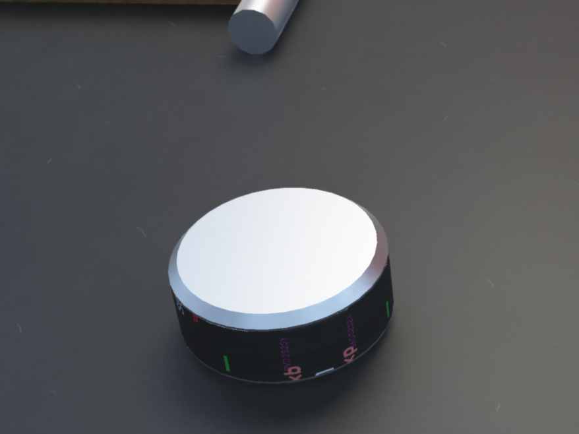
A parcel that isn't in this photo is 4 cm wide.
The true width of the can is 8 cm.
